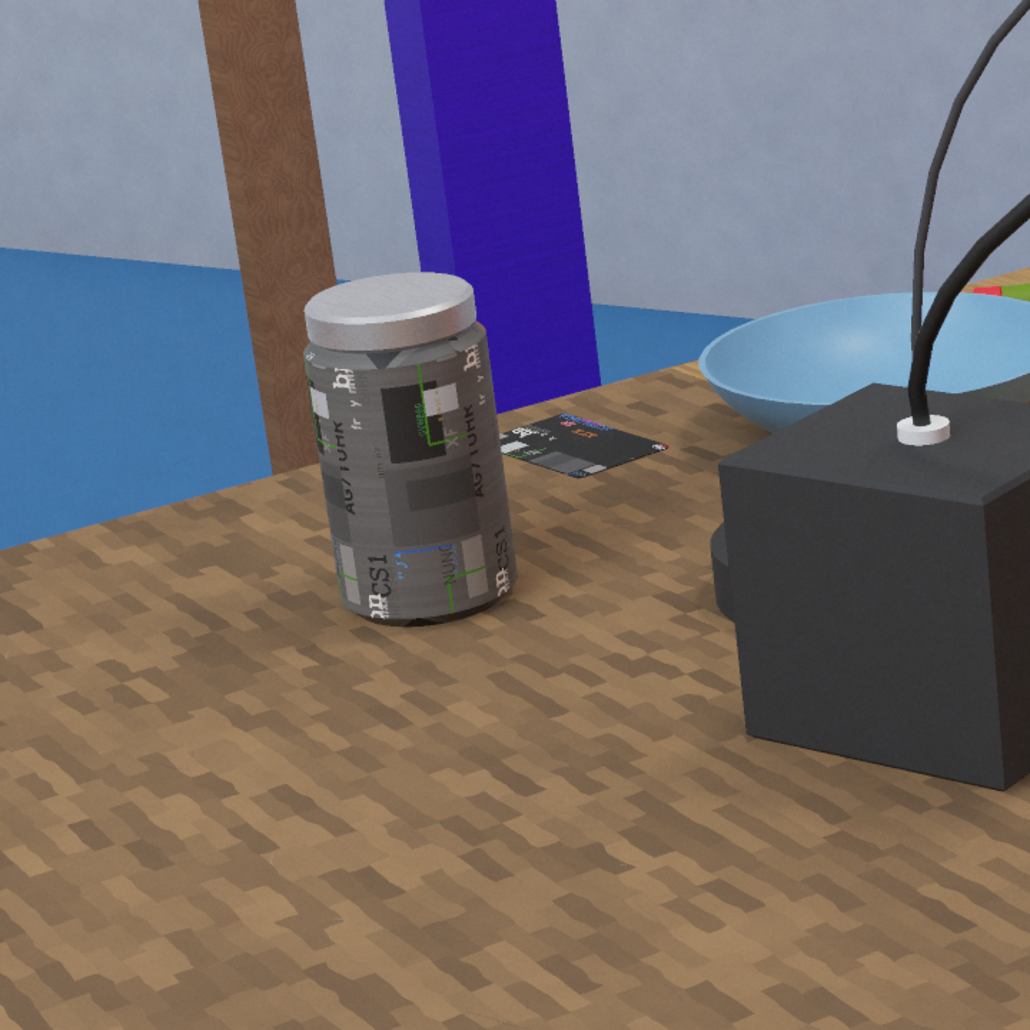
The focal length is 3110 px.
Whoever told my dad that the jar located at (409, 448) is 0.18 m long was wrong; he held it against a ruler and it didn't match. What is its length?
0.14 m

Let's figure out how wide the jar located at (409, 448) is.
0.07 m

